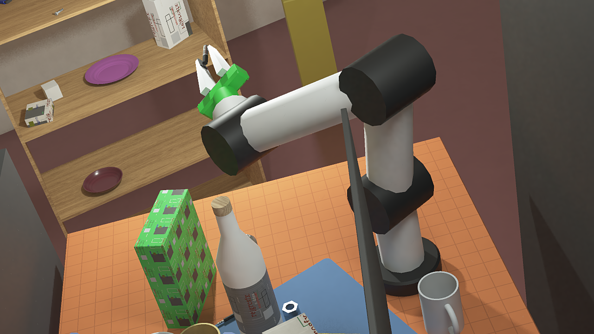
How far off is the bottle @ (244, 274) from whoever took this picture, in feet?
4.9 ft from the camera.
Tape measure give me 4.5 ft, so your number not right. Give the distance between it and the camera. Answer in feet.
4.5 ft.
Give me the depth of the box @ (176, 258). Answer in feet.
The camera is 4.9 ft from the box @ (176, 258).
